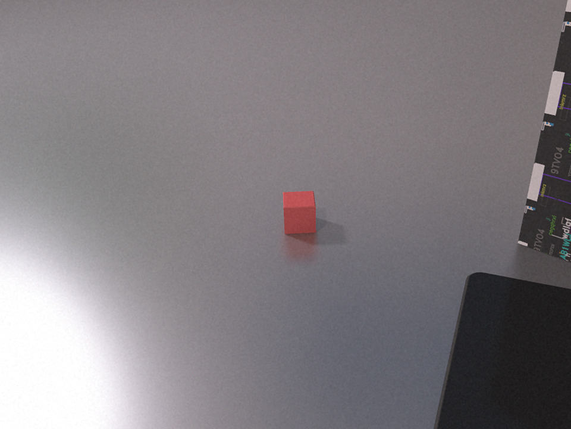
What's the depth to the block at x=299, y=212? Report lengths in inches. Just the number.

17.4

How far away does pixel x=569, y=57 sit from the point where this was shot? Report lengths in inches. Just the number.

13.9

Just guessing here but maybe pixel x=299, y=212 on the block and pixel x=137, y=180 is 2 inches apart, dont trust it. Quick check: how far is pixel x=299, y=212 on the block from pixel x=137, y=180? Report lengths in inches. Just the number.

7.1

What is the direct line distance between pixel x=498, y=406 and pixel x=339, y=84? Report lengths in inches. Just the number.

20.8

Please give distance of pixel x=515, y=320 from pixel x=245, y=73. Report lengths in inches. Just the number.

22

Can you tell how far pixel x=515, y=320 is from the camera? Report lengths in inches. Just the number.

13.7

